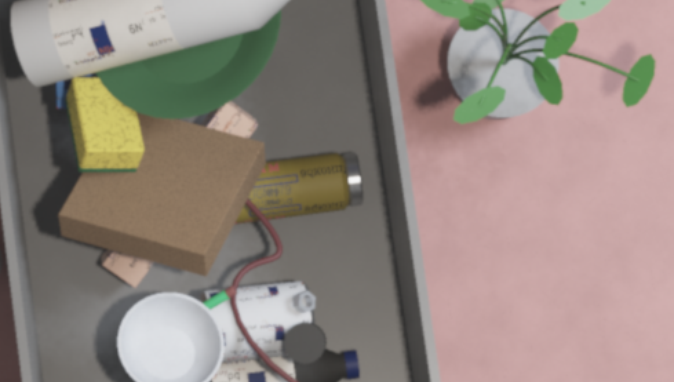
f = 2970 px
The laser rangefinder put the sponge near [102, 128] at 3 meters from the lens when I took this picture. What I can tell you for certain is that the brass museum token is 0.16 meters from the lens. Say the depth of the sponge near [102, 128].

3 meters

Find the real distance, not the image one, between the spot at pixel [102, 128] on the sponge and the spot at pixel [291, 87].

0.3 meters

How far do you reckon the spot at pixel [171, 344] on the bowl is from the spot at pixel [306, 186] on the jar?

0.2 meters

